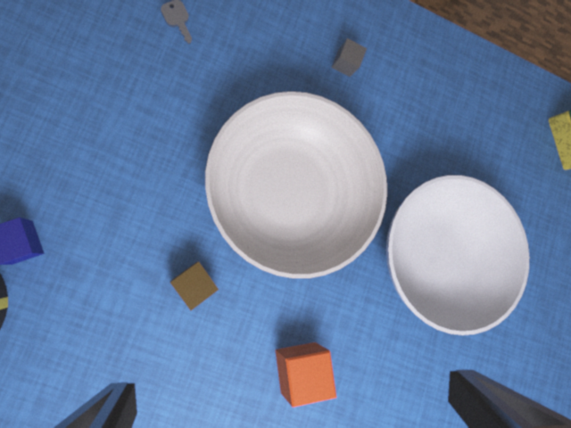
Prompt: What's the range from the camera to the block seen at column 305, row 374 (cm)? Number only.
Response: 32

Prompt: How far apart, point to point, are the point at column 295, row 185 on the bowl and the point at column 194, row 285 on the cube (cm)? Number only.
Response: 12

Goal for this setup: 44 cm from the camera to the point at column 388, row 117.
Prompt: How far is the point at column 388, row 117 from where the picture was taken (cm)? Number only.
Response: 40

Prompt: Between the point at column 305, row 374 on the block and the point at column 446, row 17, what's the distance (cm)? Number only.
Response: 167

